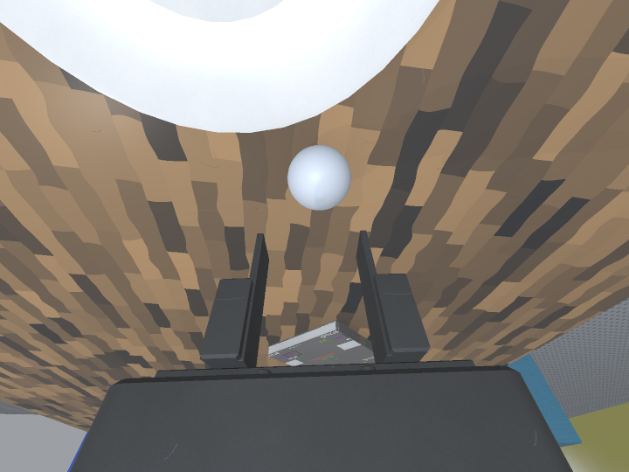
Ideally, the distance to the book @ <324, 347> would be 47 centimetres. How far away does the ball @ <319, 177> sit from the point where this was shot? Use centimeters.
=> 15.2
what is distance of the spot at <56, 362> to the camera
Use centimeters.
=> 45.5
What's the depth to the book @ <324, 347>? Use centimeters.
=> 38.4
